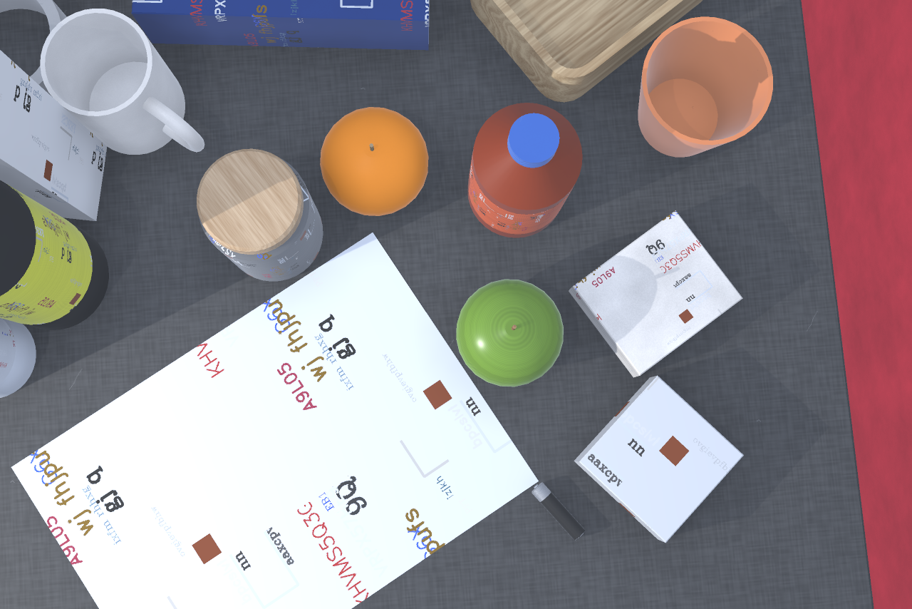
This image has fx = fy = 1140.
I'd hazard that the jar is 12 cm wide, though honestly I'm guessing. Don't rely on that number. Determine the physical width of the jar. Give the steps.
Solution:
Depth ≈ 69.6 cm
Edges: (223, 253), (299, 176)
Size in the image = √((299 - 223)² + (253 - 176)²) = 108 px
Physical size = depth × size in the image / focal length = 69.6 × 108 / 1140 = 6.6 cm
